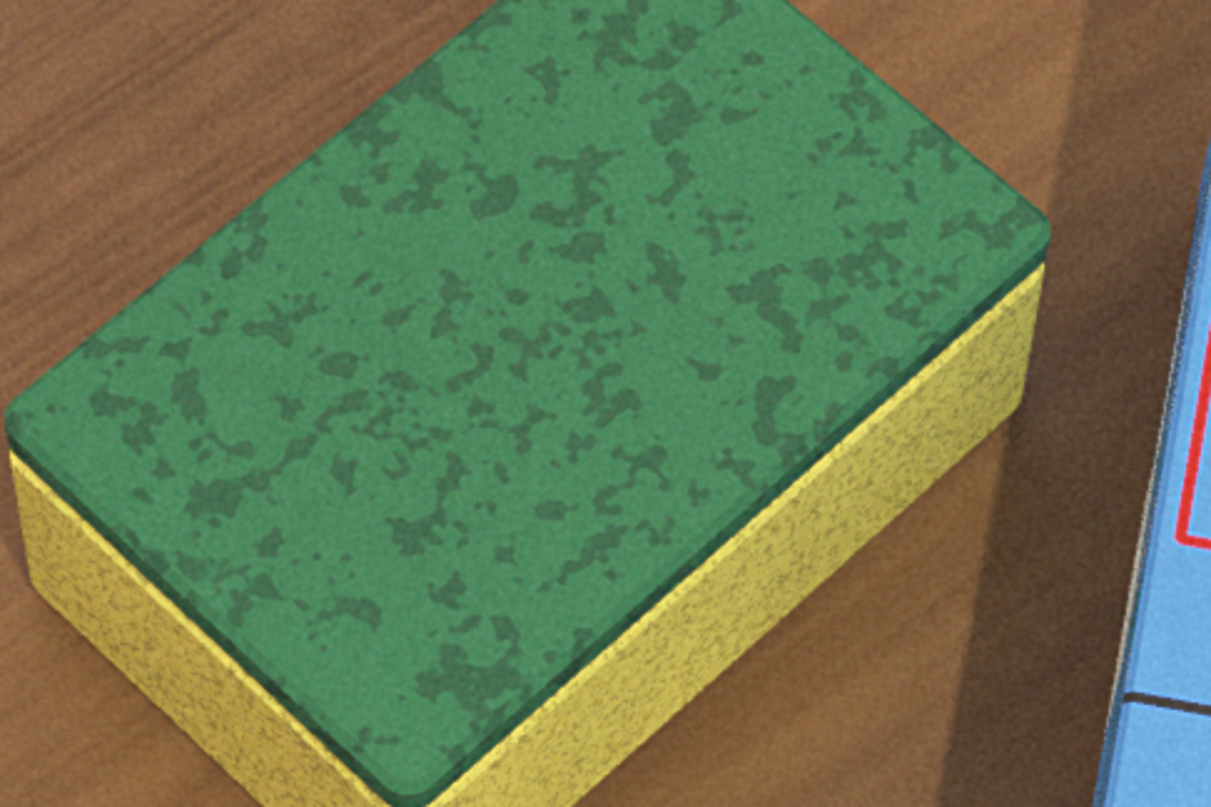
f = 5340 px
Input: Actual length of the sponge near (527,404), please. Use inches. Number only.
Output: 3.9
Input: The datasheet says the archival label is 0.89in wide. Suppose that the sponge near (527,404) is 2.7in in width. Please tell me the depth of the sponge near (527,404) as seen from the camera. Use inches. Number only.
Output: 21.2
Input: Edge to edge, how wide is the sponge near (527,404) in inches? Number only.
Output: 2.7
